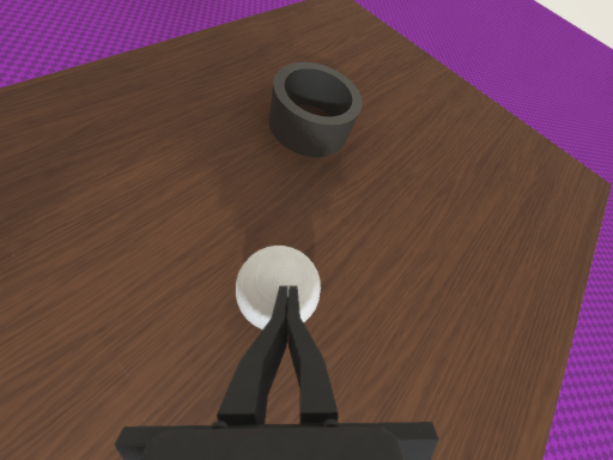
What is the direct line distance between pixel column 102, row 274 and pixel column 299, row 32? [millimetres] Approximately 431 mm
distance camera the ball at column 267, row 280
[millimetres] Approximately 178 mm
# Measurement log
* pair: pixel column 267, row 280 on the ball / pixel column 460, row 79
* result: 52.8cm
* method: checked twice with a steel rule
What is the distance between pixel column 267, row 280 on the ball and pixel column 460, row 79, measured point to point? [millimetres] 528 mm
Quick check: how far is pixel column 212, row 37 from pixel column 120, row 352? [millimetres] Approximately 406 mm
